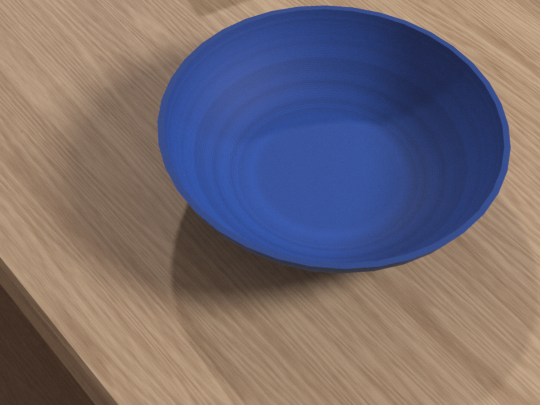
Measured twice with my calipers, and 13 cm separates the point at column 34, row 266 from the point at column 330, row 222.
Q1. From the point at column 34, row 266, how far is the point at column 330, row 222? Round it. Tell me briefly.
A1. The answer is 13 cm.

